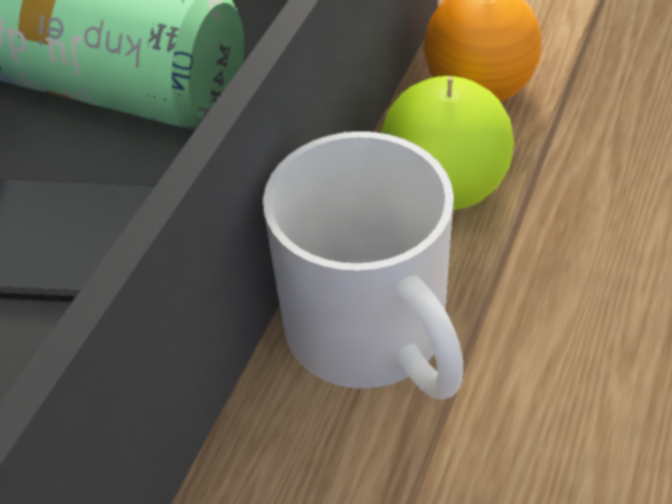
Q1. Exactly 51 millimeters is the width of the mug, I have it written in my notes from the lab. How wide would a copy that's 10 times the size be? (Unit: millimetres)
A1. 510 millimeters.

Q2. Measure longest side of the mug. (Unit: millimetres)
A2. 80 millimeters.

